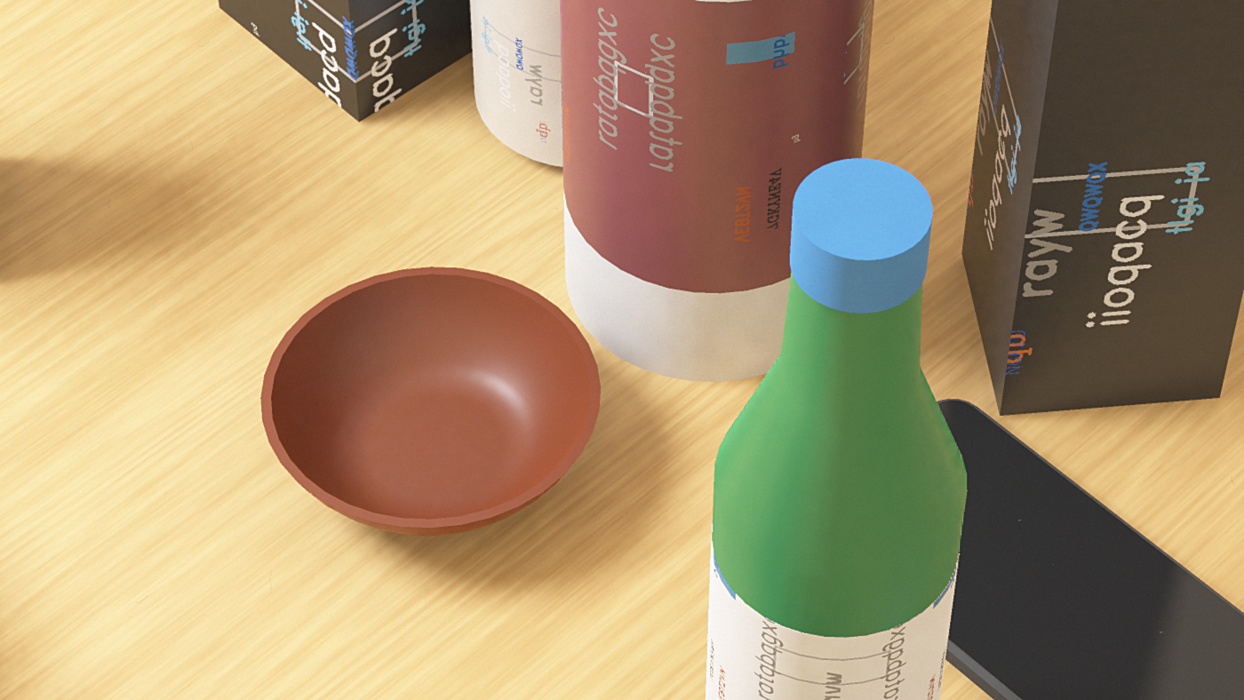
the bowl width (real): 10 centimetres
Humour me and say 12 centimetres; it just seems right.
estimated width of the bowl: 10 centimetres
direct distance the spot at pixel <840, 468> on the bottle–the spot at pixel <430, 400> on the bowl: 25 centimetres
